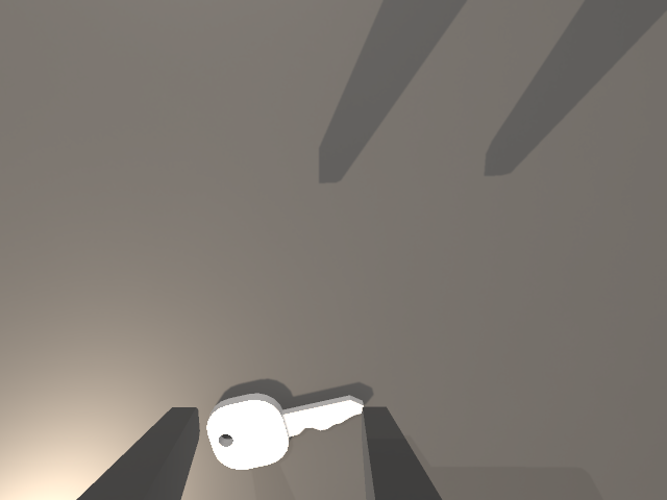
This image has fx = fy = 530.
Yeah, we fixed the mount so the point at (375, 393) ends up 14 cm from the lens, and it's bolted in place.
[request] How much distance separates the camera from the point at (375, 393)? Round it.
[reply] The camera is 14 cm from the point at (375, 393).
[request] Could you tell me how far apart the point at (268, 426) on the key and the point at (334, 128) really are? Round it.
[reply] Straight line: 8 cm.
